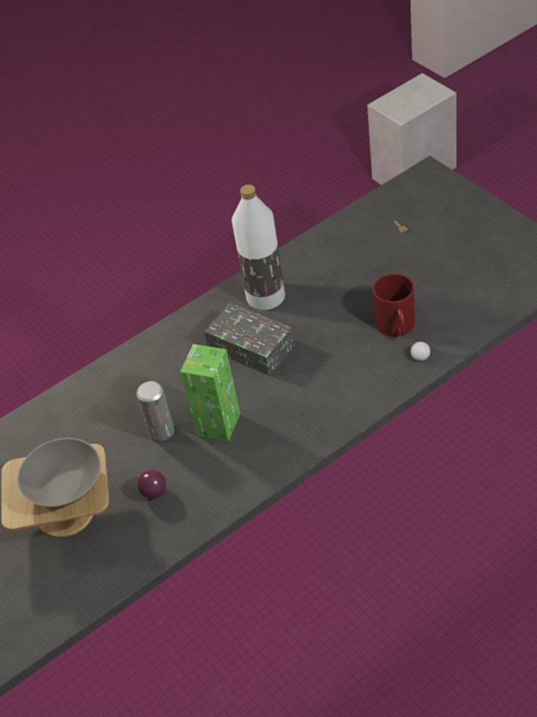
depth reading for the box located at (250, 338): 2.43 metres
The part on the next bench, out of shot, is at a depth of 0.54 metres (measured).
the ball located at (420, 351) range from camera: 2.38 metres
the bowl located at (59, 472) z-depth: 2.2 metres
